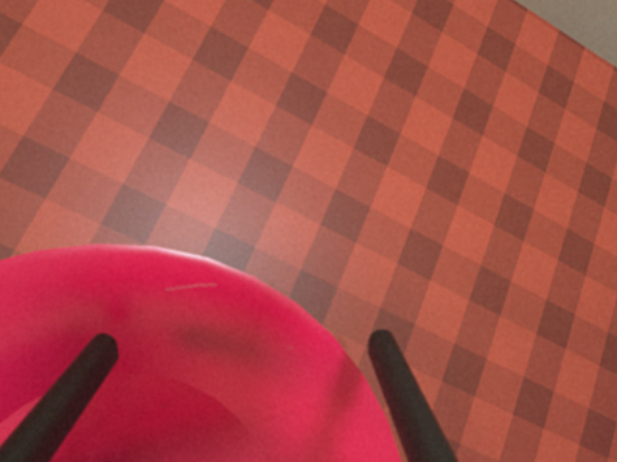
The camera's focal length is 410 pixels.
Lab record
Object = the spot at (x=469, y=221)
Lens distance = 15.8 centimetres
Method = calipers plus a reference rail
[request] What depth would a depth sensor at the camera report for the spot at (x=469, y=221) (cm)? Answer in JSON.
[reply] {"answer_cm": 15.8}
